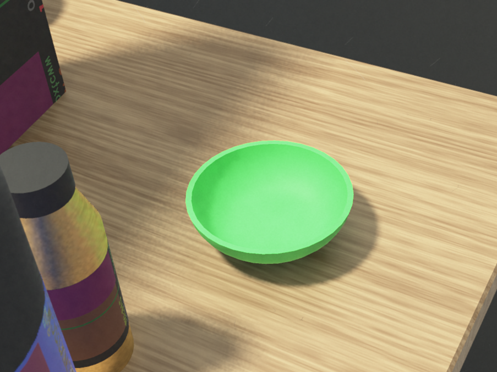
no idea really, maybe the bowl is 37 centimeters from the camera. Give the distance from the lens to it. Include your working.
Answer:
Real span ≈ 8.7 cm
Opposite edges: (185, 202), (352, 202)
Span in pixels = 352 - 185 = 167 px
Focal length ≈ 800 px
Distance = focal length × real span / span in pixels = 800 × 8.7 / 167 = 41.7 cm
